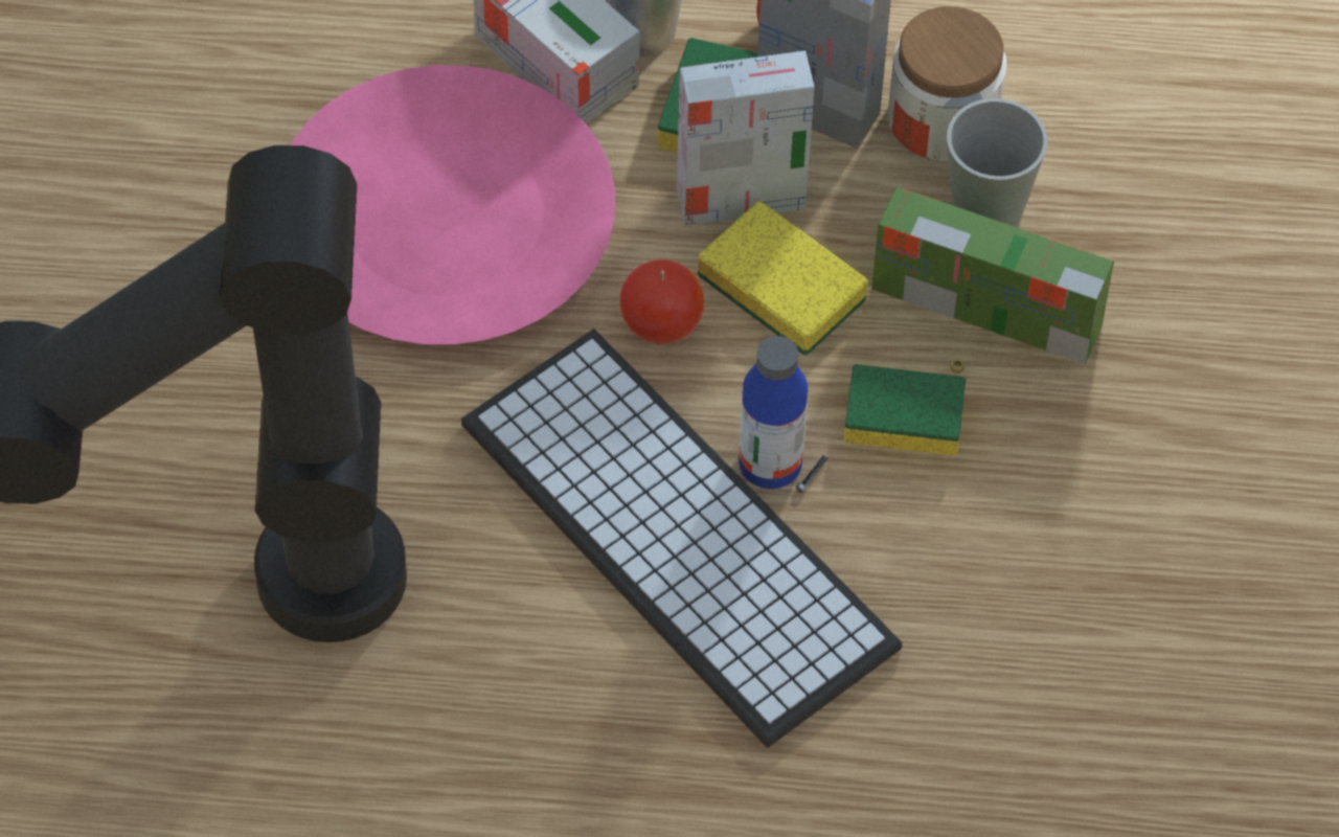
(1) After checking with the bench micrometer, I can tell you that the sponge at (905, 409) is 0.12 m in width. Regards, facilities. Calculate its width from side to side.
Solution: 0.12 m
